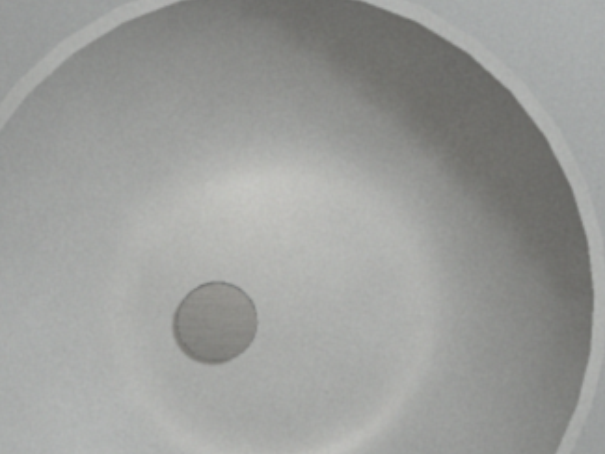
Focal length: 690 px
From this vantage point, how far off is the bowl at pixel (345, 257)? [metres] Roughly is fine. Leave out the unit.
0.16
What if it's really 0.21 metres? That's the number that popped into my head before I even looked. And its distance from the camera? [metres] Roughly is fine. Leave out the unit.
0.16
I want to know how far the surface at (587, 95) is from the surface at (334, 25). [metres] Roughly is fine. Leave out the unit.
0.07
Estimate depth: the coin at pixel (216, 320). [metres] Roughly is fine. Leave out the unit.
0.16
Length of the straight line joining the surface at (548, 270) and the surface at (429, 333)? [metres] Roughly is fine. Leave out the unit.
0.03
